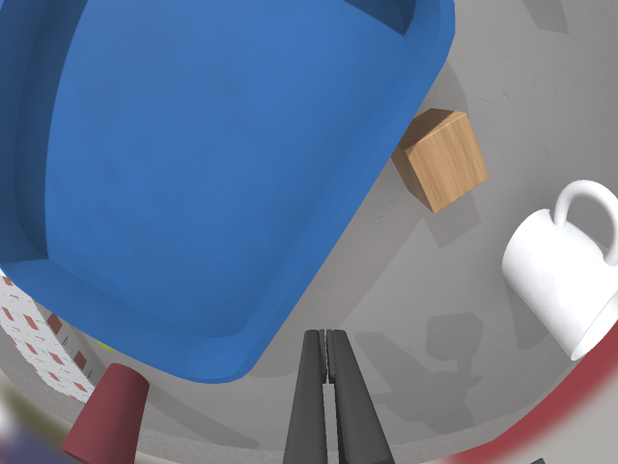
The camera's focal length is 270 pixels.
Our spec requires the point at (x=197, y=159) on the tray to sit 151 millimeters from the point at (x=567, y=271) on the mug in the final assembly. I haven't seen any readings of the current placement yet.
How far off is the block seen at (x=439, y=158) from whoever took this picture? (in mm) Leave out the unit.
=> 92
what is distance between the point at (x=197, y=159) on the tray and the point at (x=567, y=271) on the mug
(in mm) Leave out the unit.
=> 204
